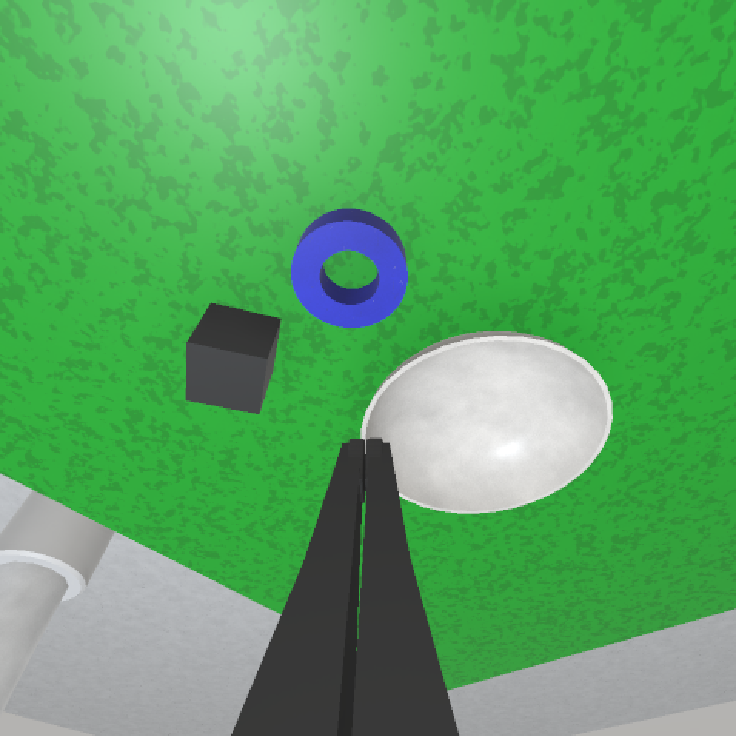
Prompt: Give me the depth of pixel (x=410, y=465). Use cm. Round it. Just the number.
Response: 33

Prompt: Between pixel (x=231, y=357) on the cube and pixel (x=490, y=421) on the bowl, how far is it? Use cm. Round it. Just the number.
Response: 18

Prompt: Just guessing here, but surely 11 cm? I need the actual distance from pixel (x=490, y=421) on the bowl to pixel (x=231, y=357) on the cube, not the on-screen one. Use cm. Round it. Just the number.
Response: 18

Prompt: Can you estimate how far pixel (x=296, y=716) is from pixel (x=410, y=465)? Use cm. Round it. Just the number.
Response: 25

